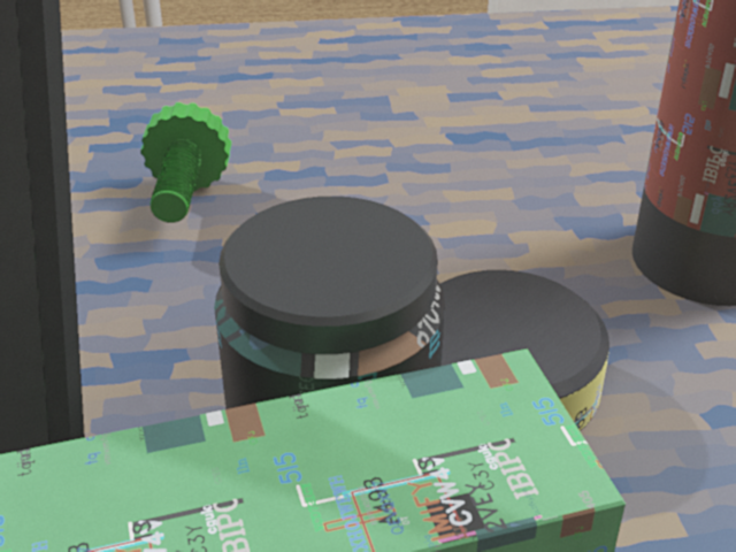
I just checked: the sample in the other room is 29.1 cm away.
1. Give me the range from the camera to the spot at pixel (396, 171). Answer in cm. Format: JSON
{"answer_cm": 58.9}
